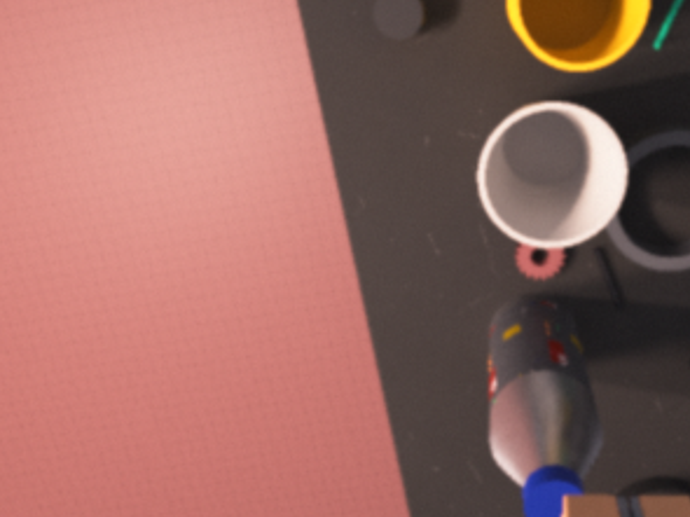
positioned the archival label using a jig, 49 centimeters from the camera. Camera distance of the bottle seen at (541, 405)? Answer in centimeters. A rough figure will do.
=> 39 centimeters
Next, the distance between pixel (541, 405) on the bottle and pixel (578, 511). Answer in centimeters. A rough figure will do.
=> 28 centimeters
